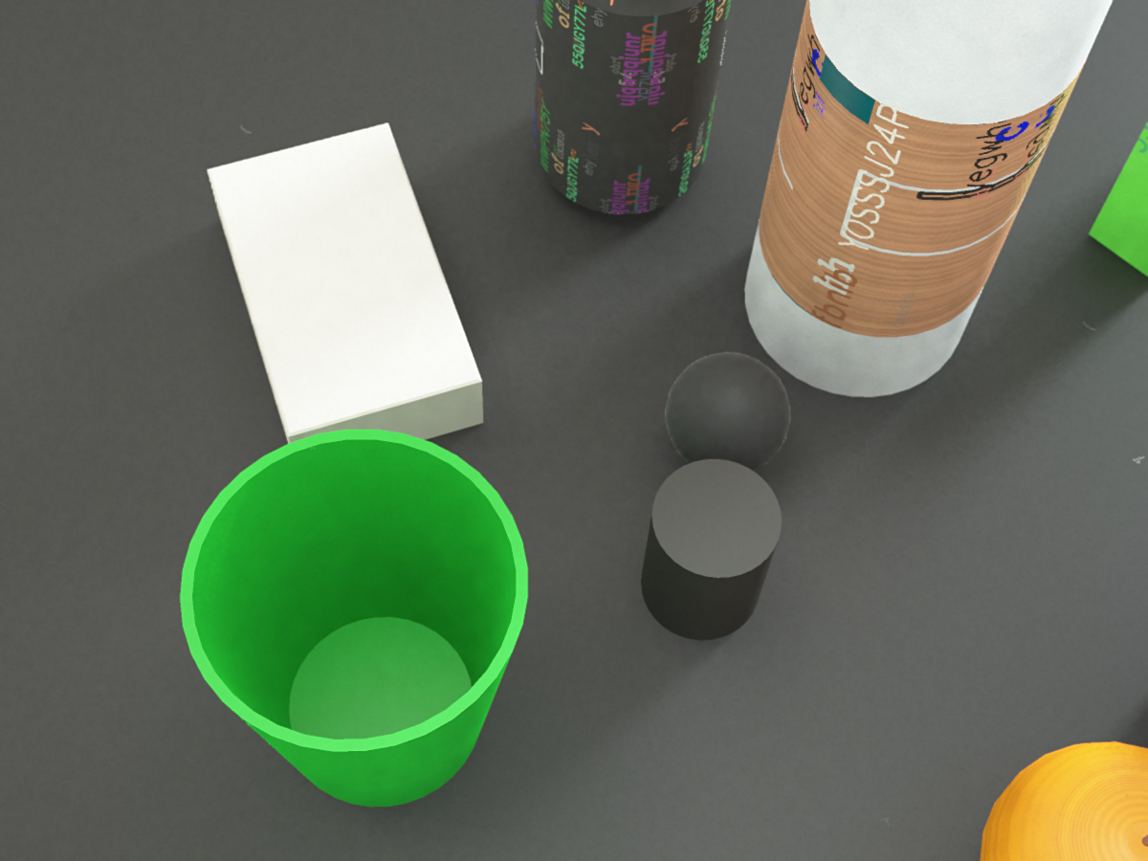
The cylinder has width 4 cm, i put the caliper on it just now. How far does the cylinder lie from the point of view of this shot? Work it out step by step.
Physical size ≈ 4.0 cm (given)
Endpoints: (648, 534), (769, 564)
Size in pixels = √((769 - 648)² + (564 - 534)²) = 125 px
Focal length ≈ 1760 px
Distance from the camera = focal length × physical size / size in pixels = 1760 × 4.0 / 125 = 56.3 cm
